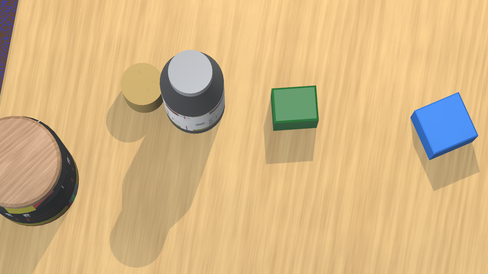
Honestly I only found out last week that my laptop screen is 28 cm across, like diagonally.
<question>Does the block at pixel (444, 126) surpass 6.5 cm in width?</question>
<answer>No</answer>
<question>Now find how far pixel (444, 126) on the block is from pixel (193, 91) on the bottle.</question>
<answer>Between pixel (193, 91) on the bottle and pixel (444, 126) on the block, the distance is 20.8 cm.</answer>
